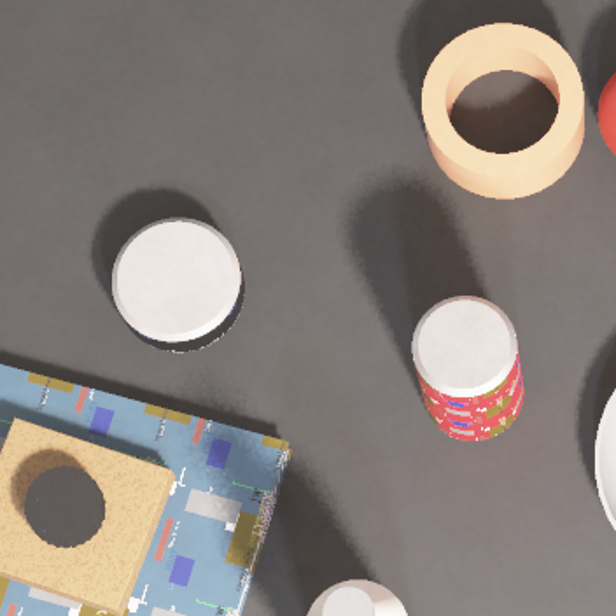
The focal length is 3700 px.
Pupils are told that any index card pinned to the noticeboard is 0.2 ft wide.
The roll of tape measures 0.3 ft across.
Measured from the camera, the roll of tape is 8.1 ft away.
